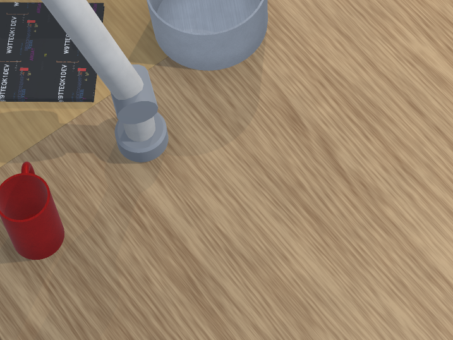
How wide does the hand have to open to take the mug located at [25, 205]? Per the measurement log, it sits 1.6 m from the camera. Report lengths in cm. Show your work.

Depth ≈ 160.0 cm (from the question)
Edges: (4, 224), (53, 201)
Size in pixels = √((53 − 4)² + (224 − 201)²) = 54 px
Focal length ≈ 1330 px
Real size = depth × size in pixels / focal length = 160.0 × 54 / 1330 = 6.5 cm
